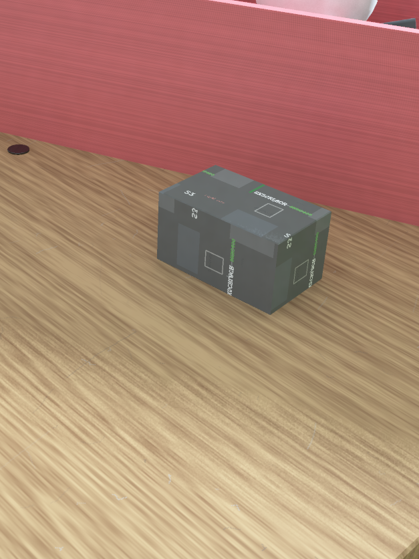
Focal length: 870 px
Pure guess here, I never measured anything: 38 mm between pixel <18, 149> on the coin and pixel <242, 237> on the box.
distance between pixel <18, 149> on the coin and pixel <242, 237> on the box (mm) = 332
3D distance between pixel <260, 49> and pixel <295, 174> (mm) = 119
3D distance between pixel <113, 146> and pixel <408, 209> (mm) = 295
